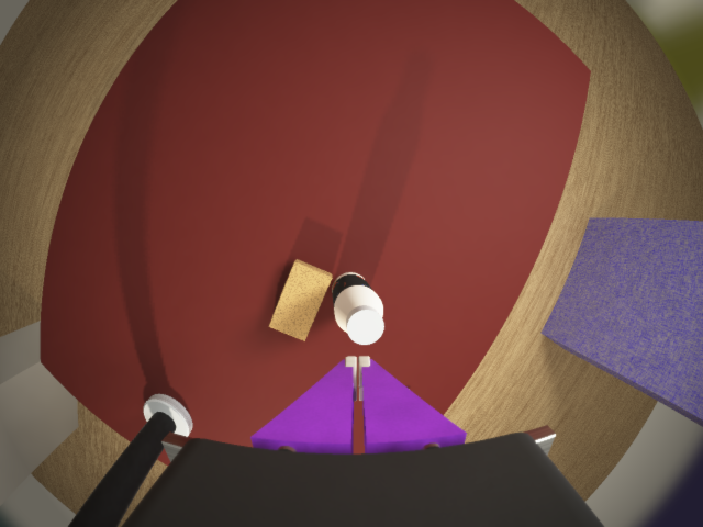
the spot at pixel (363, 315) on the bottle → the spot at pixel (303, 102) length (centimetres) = 28
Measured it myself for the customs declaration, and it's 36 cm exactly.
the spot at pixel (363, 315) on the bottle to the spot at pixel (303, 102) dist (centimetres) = 36
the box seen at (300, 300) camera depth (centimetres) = 42
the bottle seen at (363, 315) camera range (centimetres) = 28
